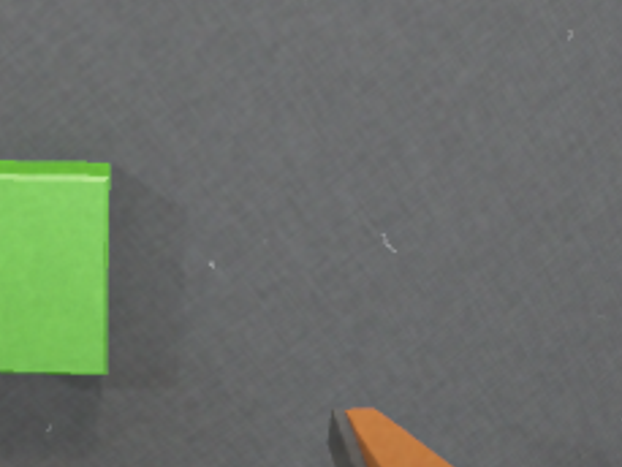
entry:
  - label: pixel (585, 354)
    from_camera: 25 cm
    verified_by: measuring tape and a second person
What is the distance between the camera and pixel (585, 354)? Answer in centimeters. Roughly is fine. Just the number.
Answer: 25
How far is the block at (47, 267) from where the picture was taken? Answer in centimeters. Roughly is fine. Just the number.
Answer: 17
